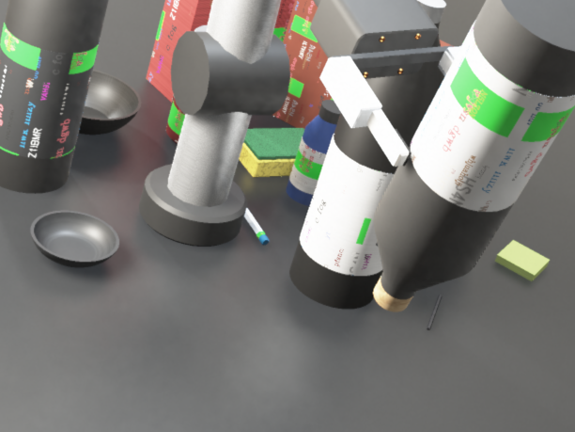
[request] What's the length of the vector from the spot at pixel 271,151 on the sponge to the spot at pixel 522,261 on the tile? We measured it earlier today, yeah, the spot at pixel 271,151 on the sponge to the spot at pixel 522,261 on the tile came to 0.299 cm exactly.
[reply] 0.299 cm can't be right. It looks like about 0.299m.
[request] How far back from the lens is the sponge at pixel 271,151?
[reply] 1.444m
